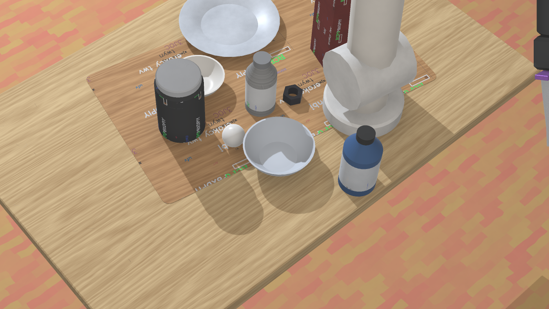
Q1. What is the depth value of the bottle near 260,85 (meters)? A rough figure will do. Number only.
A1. 1.5

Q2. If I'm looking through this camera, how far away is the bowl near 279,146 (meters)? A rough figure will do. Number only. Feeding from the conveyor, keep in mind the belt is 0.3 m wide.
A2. 1.6

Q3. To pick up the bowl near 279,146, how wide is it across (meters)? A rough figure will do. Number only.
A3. 0.1

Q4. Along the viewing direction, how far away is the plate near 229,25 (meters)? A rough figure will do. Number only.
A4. 1.7

